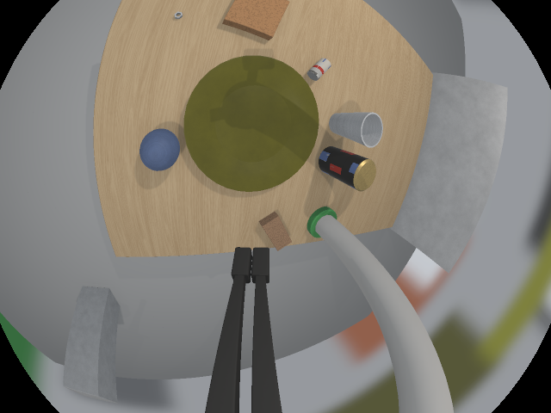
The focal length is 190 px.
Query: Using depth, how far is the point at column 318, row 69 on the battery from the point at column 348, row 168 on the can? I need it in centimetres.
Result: Approx. 20.4 centimeters.
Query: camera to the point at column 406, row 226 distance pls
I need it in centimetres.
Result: Approx. 66.9 centimeters.
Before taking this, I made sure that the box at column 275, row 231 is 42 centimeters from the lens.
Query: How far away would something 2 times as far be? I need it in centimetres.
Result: 84 centimeters.
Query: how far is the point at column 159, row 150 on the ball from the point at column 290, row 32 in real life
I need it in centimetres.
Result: Approx. 32.1 centimeters.
